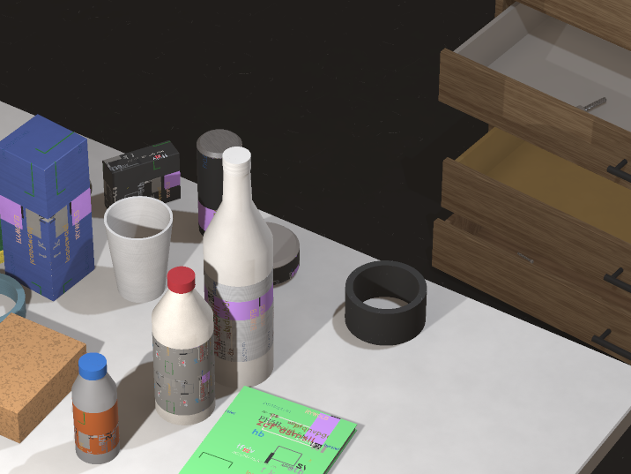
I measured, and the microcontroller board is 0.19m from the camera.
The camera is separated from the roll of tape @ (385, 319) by 3.2m.
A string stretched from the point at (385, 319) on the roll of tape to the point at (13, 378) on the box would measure 0.4m.
